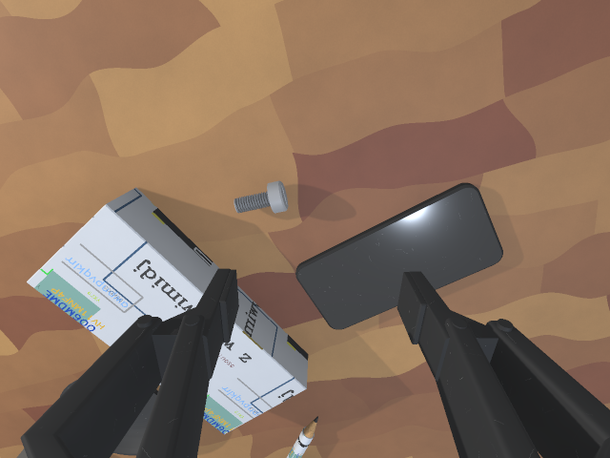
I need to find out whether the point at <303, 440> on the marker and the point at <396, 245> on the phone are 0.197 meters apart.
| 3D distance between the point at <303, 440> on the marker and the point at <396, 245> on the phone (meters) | 0.244 |
